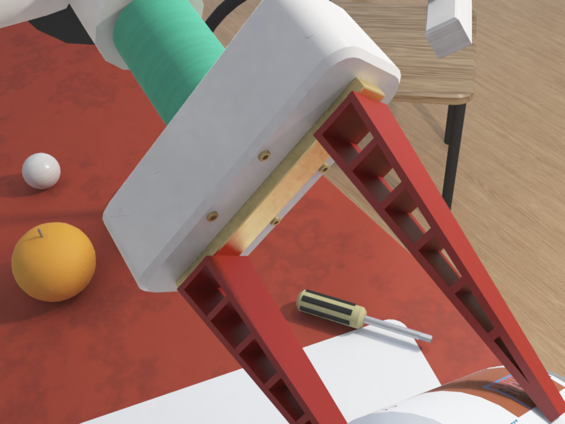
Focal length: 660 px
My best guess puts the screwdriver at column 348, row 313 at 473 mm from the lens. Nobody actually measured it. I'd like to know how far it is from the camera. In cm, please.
56.8 centimetres

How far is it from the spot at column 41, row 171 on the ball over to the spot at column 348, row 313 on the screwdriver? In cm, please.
37.1 centimetres

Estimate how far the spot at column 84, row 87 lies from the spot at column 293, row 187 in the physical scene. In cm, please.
68.2 centimetres

